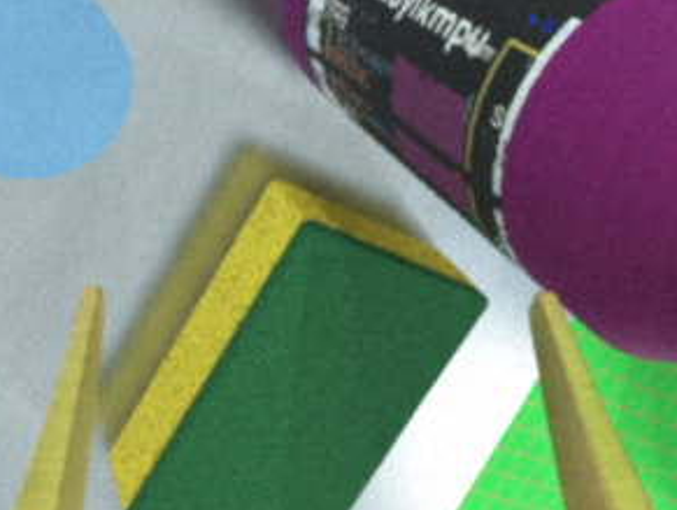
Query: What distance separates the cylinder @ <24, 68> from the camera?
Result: about 20.1 centimeters
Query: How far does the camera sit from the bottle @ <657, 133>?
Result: about 14.6 centimeters
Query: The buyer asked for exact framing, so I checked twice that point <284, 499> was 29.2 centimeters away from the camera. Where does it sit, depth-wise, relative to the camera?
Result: 29.2 centimeters
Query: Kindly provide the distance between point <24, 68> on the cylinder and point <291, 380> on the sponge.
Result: about 11.9 centimeters
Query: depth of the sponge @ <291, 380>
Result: about 27 centimeters
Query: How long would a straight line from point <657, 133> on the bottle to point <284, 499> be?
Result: about 18.7 centimeters
